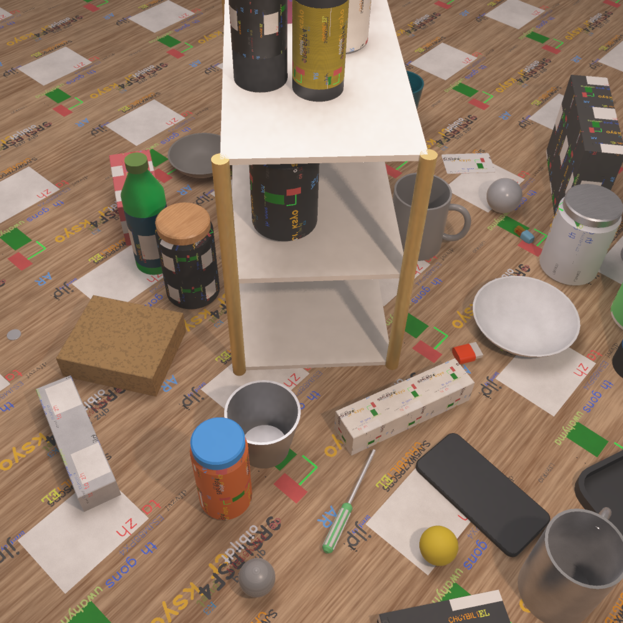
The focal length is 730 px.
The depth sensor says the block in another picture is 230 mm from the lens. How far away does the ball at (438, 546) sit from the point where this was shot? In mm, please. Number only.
787
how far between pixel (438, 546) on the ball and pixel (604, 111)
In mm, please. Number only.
731
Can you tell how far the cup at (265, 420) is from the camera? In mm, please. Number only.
918
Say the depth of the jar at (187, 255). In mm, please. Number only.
963
